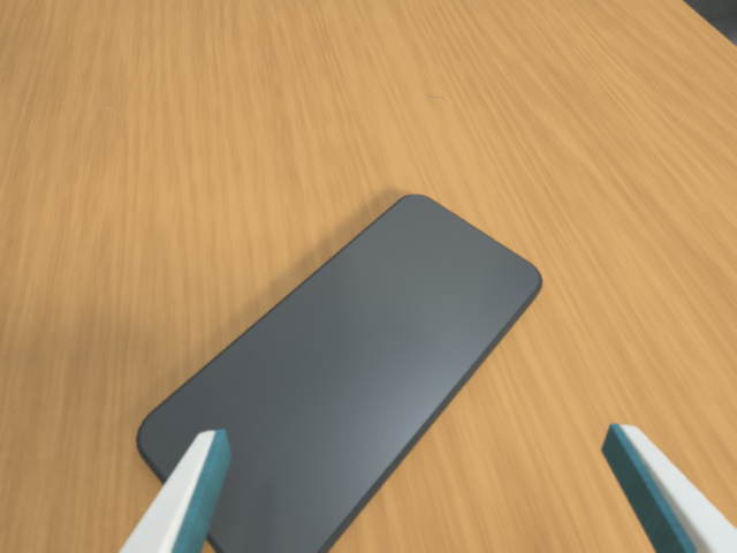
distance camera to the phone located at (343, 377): 15.6 centimetres
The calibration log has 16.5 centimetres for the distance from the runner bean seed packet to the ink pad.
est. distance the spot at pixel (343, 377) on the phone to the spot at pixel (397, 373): 1.9 centimetres
